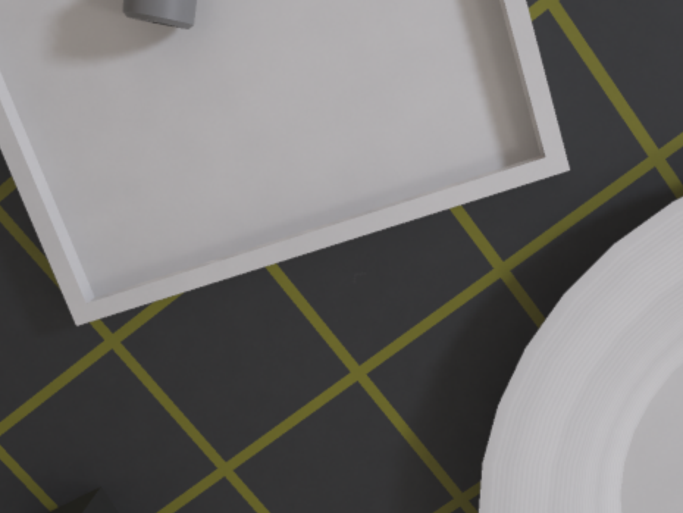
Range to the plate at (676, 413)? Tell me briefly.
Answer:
It's roughly 23.3cm from the lens.
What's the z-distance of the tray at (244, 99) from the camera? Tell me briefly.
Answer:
Looks like 22.2cm.
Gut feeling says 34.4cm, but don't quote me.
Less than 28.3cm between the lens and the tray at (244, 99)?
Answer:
yes
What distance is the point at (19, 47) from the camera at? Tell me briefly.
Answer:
22.2cm or so.
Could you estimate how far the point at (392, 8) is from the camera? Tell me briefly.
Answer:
Around 21.5cm.
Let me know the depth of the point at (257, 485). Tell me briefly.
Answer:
Somewhere near 25cm.
